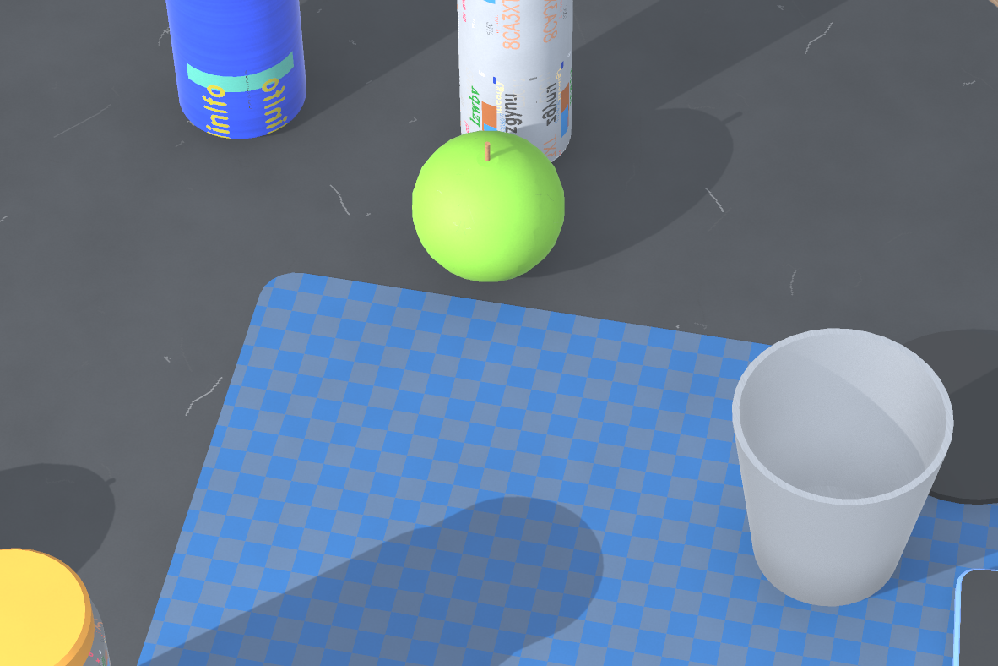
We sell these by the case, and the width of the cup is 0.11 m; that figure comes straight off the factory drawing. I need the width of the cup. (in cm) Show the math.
Actual span = 11.0 cm (given)
Answer: 11.0 cm
